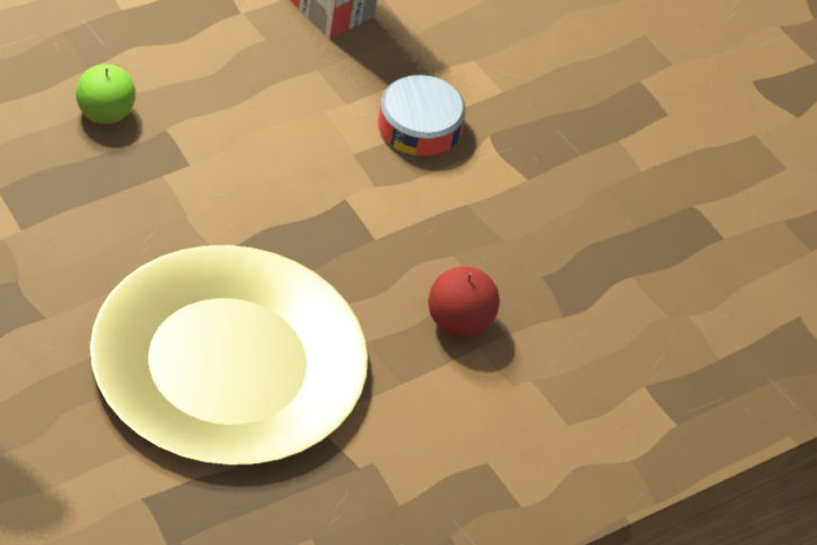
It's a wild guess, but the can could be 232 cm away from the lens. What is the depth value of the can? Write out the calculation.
Actual span ≈ 8.3 cm
Edges: (380, 109), (463, 122)
Span in pixels = √((463 − 380)² + (122 − 109)²) = 84 px
Focal length ≈ 2570 px
Distance from the camera = focal length × actual span / span in pixels = 2570 × 8.3 / 84 = 253.9 cm
